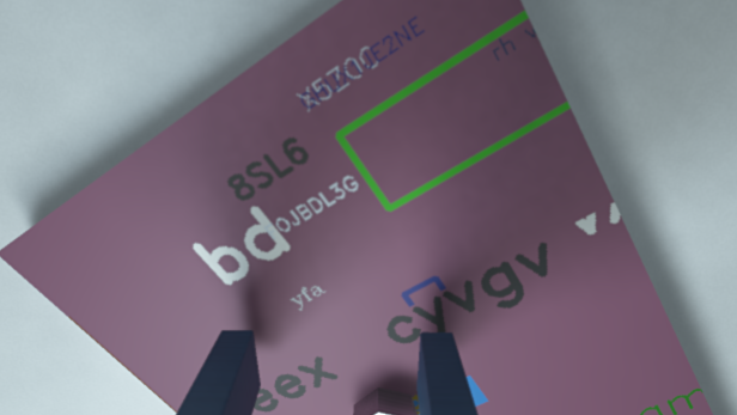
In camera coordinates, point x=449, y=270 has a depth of 124 millimeters.
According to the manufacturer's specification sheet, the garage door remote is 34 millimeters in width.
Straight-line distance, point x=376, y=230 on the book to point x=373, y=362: 46 millimeters.
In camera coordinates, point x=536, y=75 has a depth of 102 millimeters.
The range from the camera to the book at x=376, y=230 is 119 millimeters.
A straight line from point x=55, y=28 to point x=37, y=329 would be 102 millimeters long.
